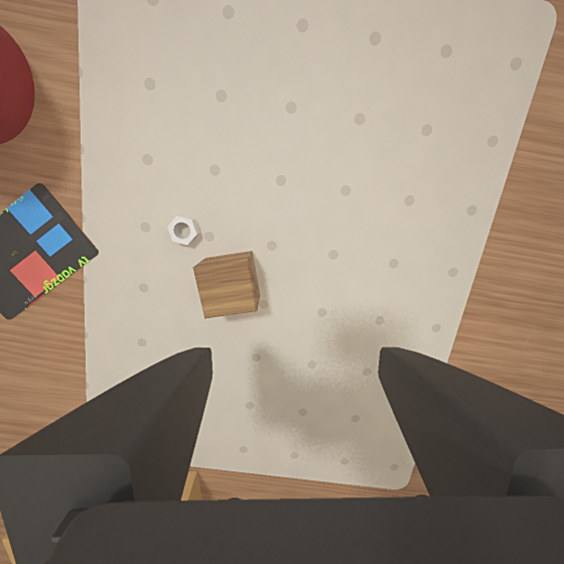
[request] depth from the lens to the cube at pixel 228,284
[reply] 6.8 inches.
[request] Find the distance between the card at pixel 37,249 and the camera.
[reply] Looks like 7.8 inches.
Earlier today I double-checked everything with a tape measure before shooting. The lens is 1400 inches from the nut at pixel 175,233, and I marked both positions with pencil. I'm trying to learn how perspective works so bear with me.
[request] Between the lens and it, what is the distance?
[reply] I think there's been a mix-up: it looks like 7.5 inches, not 1400 inches.
